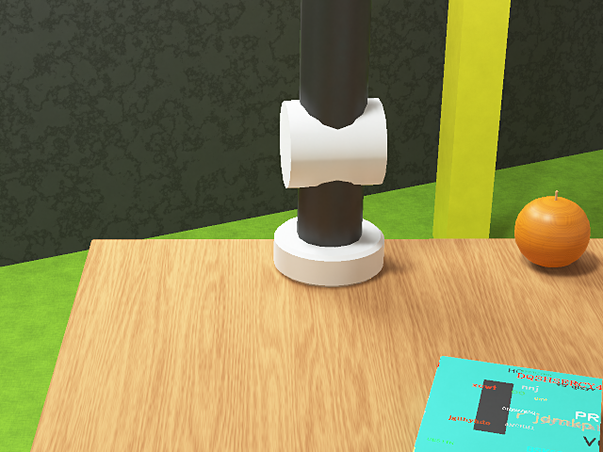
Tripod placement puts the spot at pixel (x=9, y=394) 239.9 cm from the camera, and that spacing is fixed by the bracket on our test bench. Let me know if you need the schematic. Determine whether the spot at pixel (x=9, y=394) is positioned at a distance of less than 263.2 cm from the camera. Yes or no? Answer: Yes
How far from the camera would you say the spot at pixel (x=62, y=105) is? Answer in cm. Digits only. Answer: 284.4
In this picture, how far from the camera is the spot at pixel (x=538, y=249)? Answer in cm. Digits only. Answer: 105.5
